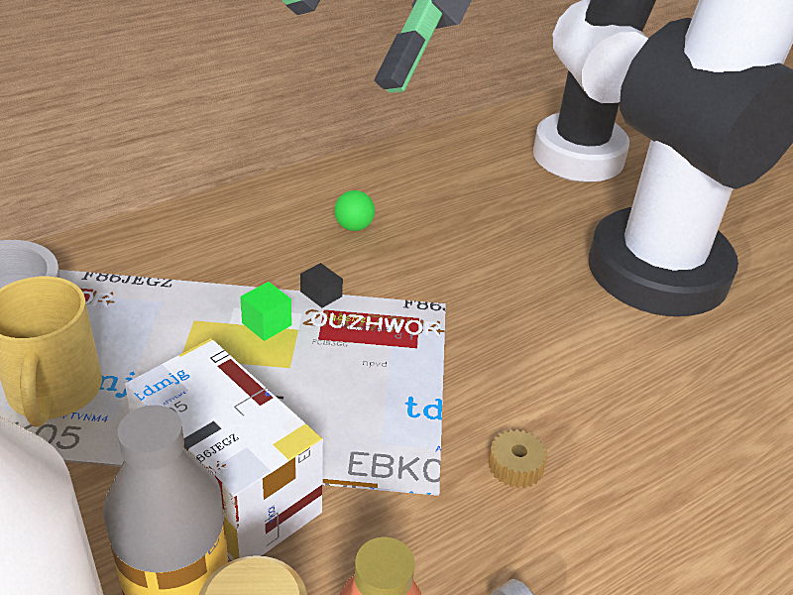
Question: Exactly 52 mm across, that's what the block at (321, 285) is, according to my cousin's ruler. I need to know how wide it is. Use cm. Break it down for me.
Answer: Actual span ~ 5.2 cm (given)
There's nothing to calculate: the width is 5.2 cm.
